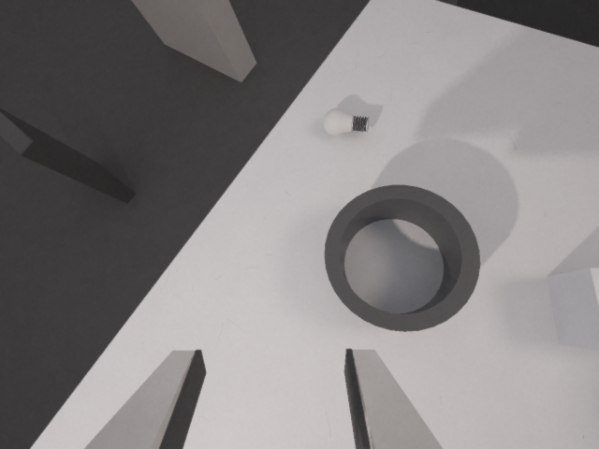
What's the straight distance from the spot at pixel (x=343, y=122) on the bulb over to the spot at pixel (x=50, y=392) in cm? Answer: Somewhere around 135.3 centimeters.
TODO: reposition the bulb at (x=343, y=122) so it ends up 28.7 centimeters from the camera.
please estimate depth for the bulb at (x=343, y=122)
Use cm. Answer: The bulb at (x=343, y=122) sits about 26.3 centimeters away.
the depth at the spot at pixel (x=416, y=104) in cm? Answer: Around 27.4 centimeters.
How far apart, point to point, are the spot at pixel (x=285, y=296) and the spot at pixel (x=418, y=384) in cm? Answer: About 11.7 centimeters.
